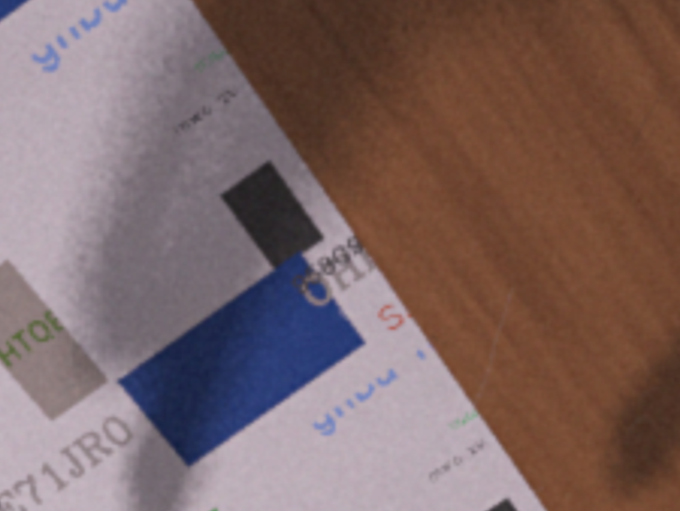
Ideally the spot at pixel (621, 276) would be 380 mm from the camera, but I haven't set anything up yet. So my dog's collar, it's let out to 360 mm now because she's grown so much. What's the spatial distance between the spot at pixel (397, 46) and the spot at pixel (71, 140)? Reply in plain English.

Taking depth into account, the spot at pixel (397, 46) and the spot at pixel (71, 140) are 59 mm apart.

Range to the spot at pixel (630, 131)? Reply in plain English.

The spot at pixel (630, 131) has a depth from the camera of 198 mm.

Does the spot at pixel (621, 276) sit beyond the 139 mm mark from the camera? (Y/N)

Y

